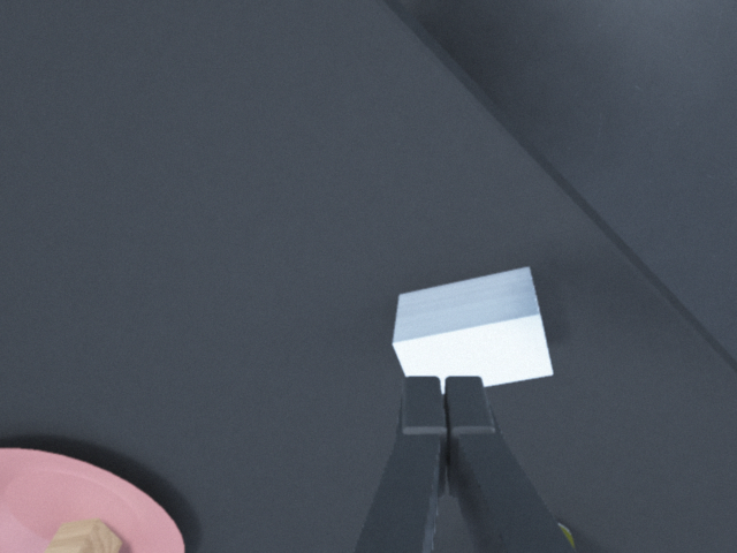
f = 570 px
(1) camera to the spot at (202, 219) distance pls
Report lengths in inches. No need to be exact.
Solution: 10
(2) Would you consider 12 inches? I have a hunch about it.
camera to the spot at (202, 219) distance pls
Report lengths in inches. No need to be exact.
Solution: 10
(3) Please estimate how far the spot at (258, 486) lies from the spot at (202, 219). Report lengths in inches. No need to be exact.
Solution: 8
